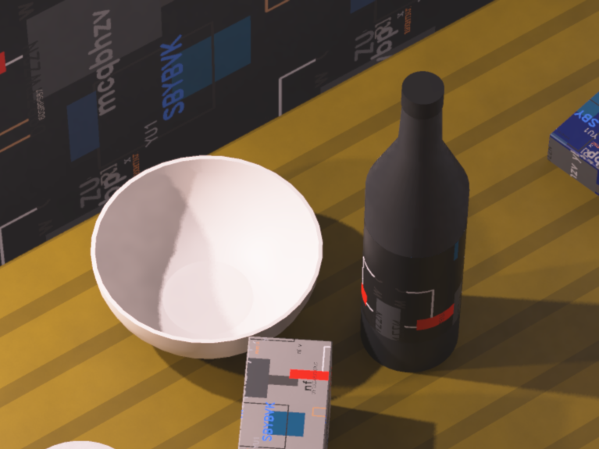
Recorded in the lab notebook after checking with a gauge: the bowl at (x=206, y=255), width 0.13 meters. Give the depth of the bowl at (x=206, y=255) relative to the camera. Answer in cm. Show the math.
Actual span = 13.0 cm (from the question)
Edge pixels: (91, 256), (321, 256)
Span in the image = 321 - 91 = 230 px
Focal length ~ 3450 px
Depth = focal length * actual span / span in the image = 3450 * 13.0 / 230 = 195.0 cm
